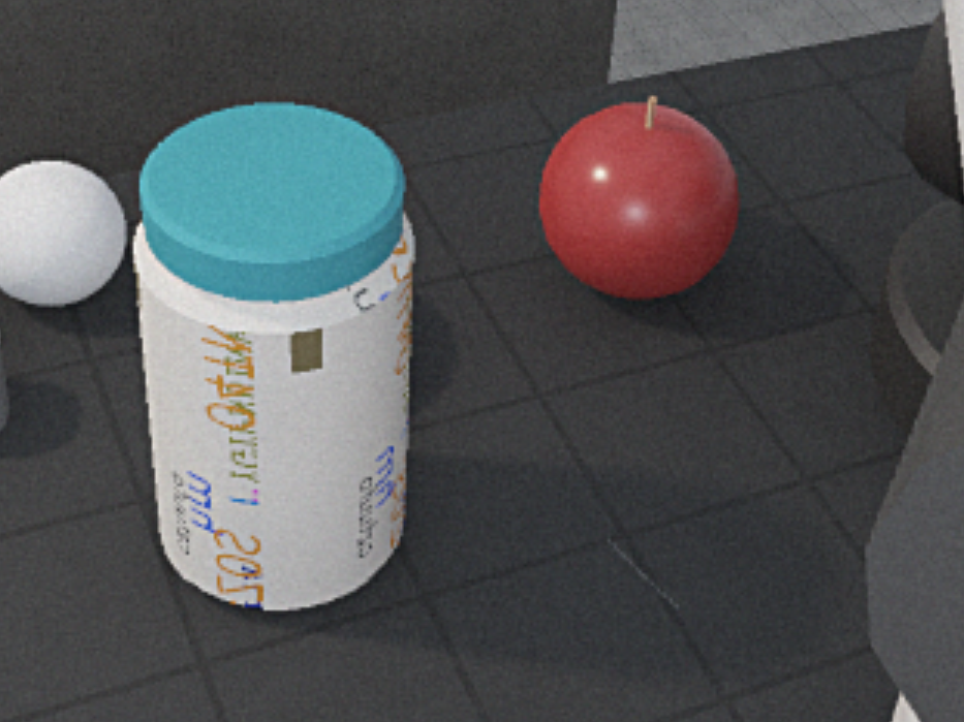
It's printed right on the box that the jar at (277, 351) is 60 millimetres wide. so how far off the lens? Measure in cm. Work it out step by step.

Physical span ≈ 6.0 cm, as given
Opposite edges: (144, 356), (407, 356)
Span in the image = 407 - 144 = 263 px
Focal length ≈ 1780 px
Depth = focal length · physical span / span in the image = 1780 · 6.0 / 263 = 40.6 cm
